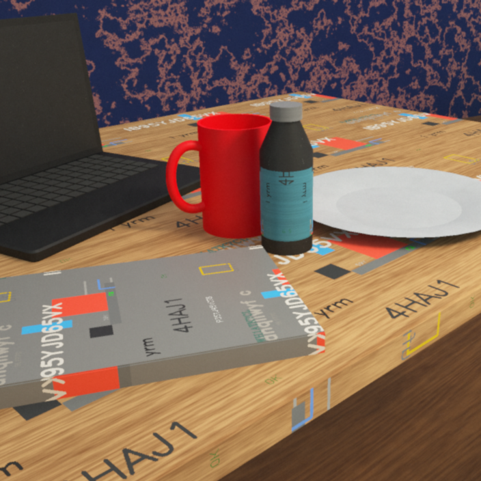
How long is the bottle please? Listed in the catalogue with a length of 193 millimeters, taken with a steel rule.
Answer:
193 millimeters
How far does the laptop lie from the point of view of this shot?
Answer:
1183 millimeters
